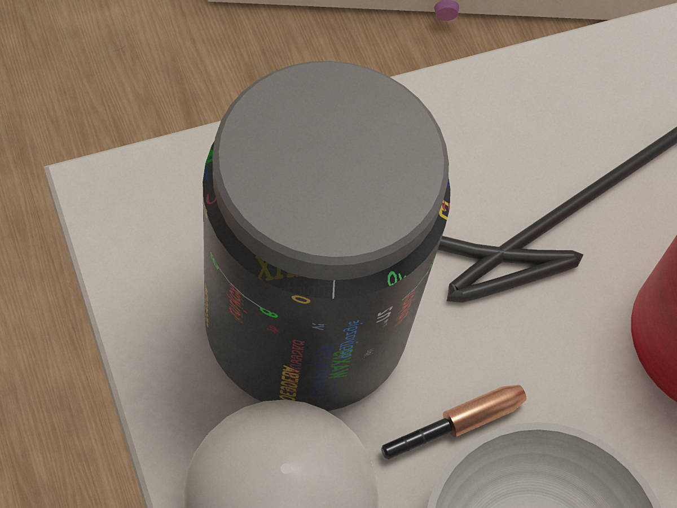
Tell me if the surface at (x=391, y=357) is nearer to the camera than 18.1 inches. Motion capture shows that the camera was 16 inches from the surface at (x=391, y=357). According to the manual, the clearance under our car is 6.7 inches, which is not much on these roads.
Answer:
Yep
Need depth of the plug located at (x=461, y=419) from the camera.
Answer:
16.4 inches
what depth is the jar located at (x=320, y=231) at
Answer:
13.1 inches
